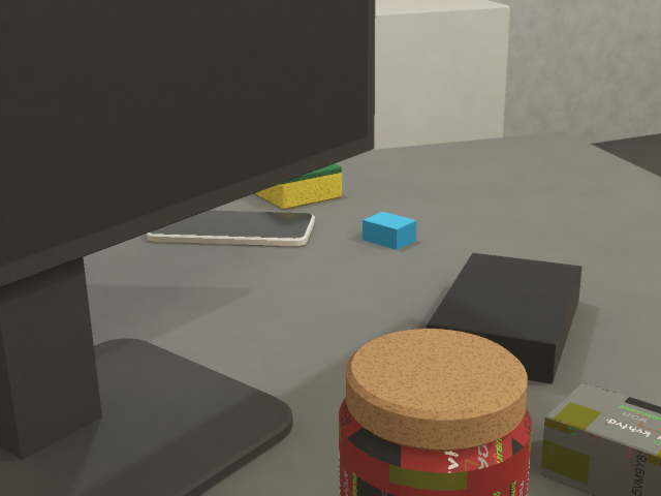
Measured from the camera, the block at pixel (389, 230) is 81cm away.
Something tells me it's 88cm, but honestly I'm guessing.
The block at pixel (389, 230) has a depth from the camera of 81cm.
